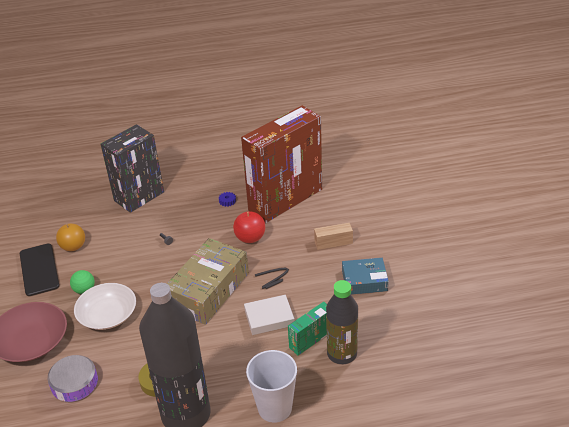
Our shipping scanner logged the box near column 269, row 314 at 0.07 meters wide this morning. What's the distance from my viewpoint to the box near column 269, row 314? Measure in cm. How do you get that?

Actual size ≈ 7.0 cm (your figure)
Opposite edges: (247, 319), (290, 309)
Size in the image = √((290 - 247)² + (319 - 309)²) = 44 px
Focal length ≈ 800 px
Distance from the camera = focal length · actual size / size in the image = 800 · 7.0 / 44 = 127.3 cm
